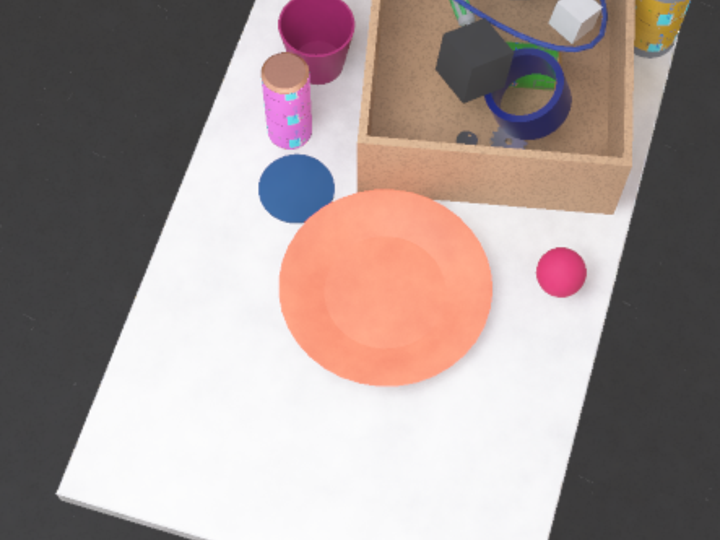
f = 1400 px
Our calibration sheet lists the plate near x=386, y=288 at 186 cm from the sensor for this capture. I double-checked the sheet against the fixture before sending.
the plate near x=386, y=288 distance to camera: 186 cm
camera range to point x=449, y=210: 188 cm
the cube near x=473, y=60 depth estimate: 180 cm
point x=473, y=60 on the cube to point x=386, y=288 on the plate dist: 32 cm
